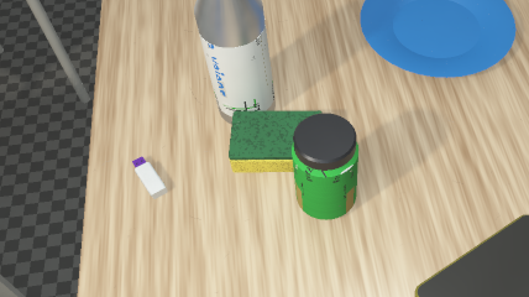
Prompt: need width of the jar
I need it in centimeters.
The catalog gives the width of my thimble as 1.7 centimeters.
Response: 5.8 centimeters wide.

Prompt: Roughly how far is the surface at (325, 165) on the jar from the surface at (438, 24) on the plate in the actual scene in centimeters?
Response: Roughly 33 centimeters.

